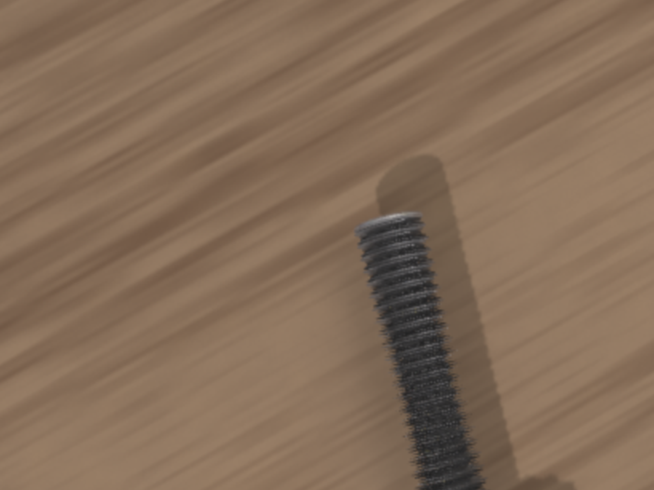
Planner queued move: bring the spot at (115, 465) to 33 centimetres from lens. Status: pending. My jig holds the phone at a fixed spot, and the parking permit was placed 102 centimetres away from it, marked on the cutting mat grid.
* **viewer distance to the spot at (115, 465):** 26.3 centimetres
